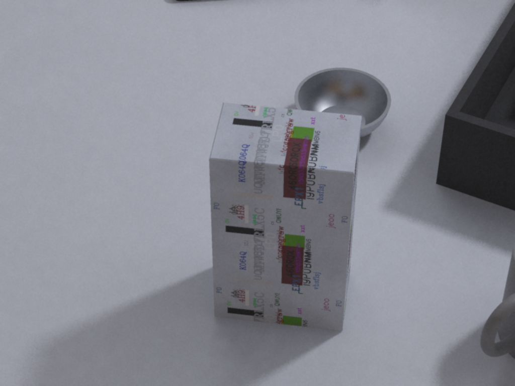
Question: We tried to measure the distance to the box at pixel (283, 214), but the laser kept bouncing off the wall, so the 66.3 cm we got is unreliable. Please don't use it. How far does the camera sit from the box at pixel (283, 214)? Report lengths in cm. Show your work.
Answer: True span ≈ 9.7 cm
Opposite edges: (210, 211), (353, 222)
Span in the image = √((353 − 210)² + (222 − 211)²) = 143 px
Focal length ≈ 1310 px
Depth = focal length × true span ÷ span in the image = 1310 × 9.7 ÷ 143 = 88.9 cm
